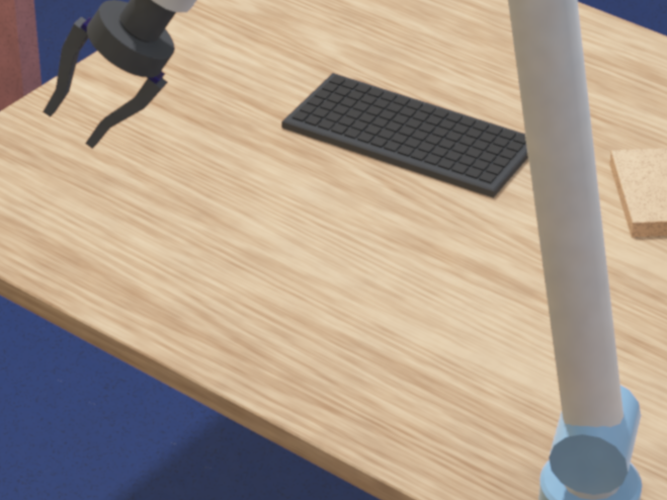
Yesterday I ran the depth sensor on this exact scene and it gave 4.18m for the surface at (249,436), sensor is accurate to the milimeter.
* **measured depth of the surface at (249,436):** 4.18m
